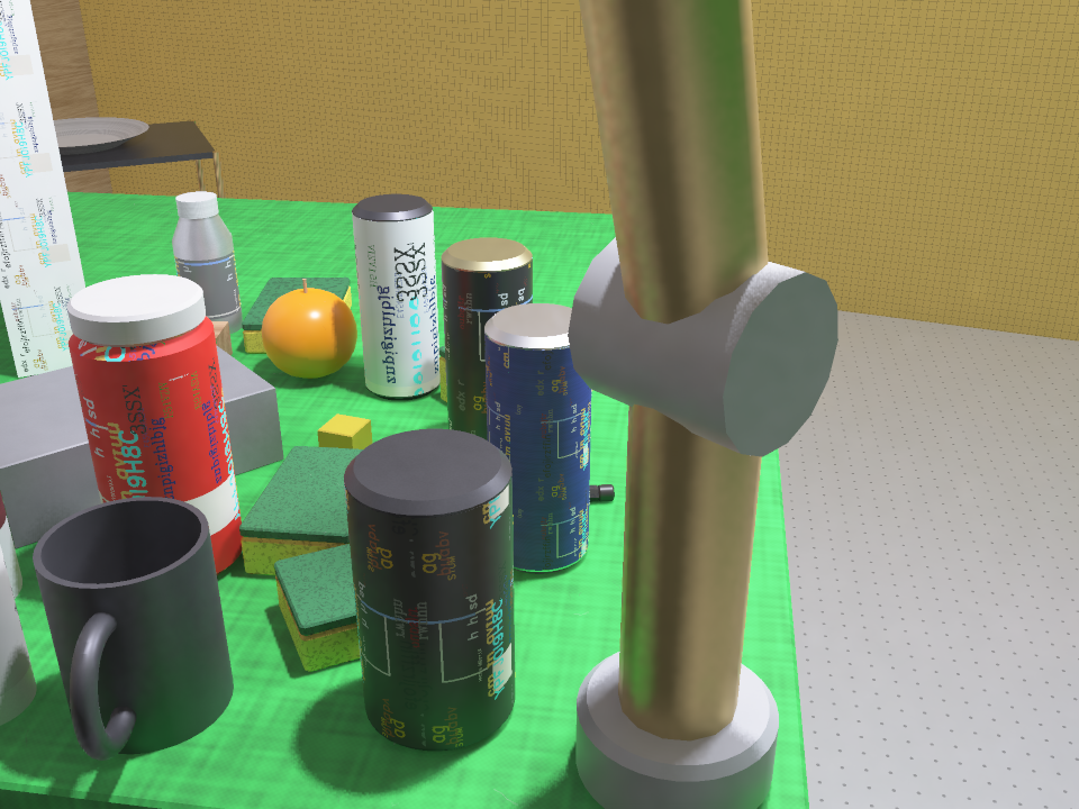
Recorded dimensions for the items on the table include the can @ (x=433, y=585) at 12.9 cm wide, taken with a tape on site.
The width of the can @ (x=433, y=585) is 12.9 cm.
